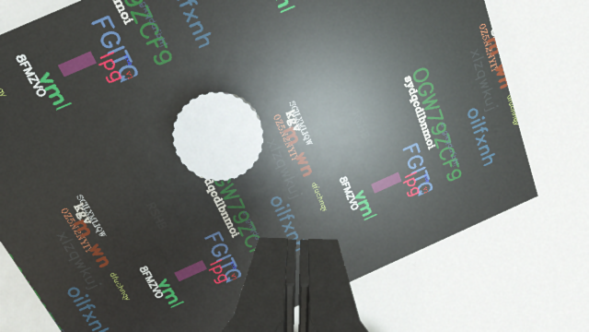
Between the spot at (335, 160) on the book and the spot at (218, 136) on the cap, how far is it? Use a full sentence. Measured in 3D, the distance from the spot at (218, 136) on the cap to the spot at (335, 160) on the book is 2.3 in.
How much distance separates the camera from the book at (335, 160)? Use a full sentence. The distance between the lens and the book at (335, 160) is 6.1 in.
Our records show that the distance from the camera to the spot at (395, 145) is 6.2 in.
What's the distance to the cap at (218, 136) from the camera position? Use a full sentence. The cap at (218, 136) has a depth from the camera of 4.7 in.
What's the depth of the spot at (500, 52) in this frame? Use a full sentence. Measured from the camera, the spot at (500, 52) is 6.6 in away.
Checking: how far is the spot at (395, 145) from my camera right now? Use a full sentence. The range from the camera to the spot at (395, 145) is 6.2 in.
